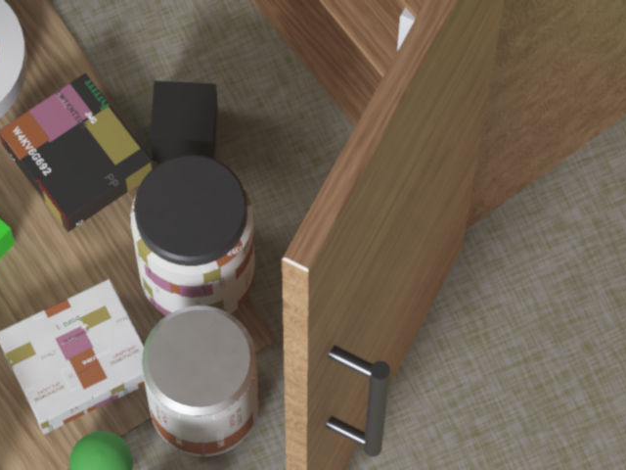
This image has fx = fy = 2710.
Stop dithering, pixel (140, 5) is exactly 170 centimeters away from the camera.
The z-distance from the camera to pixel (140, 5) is 170 centimeters.
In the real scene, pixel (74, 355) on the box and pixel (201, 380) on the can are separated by 11 centimeters, point to point.
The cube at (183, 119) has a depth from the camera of 163 centimeters.
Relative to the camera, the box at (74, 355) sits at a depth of 159 centimeters.
